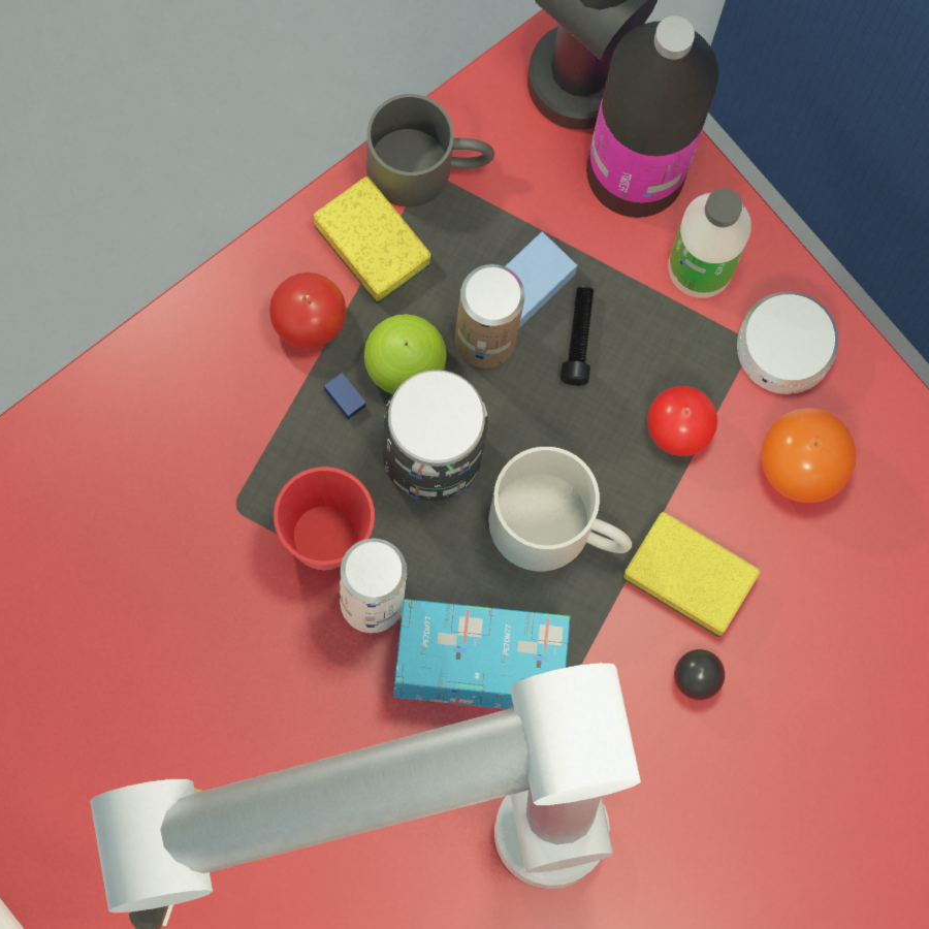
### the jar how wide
I'd estimate 0.08 metres.

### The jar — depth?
Roughly 2.4 metres from the viewpoint.

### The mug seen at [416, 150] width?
Just about 0.09 metres.

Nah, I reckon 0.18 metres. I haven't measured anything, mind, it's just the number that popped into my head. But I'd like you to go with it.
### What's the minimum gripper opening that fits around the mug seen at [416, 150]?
roughly 0.09 metres

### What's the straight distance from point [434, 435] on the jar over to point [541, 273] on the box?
Looks like 0.22 metres.

